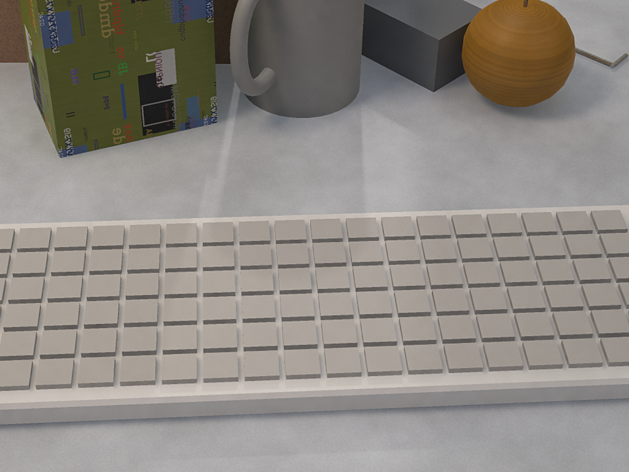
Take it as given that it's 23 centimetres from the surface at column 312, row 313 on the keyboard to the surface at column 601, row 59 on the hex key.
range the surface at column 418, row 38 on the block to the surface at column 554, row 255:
14 centimetres
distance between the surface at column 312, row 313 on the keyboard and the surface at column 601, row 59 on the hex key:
23 centimetres
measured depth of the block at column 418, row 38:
54.3 centimetres
